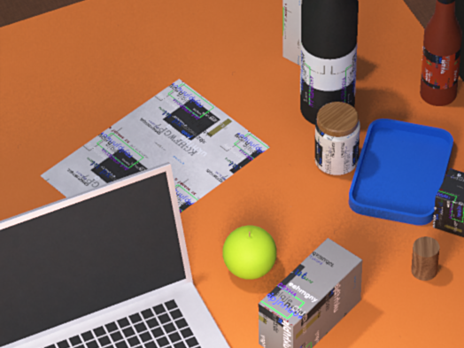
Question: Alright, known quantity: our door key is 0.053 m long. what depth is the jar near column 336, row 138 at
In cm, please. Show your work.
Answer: Actual size ≈ 11.6 cm
Edge pixels: (336, 174), (338, 102)
Size in pixels = √((338 - 336)² + (174 - 102)²) = 72 px
Focal length ≈ 2210 px
Depth = focal length × actual size / size in pixels = 2210 × 11.6 / 72 = 356.1 cm
